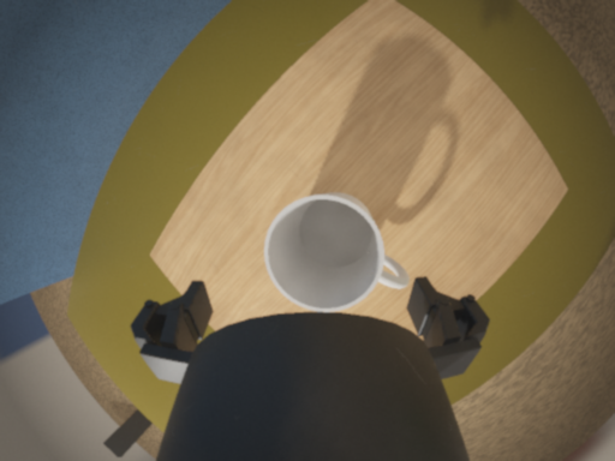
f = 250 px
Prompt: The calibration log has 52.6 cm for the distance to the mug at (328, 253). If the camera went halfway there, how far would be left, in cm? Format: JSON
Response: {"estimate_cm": 26.3}

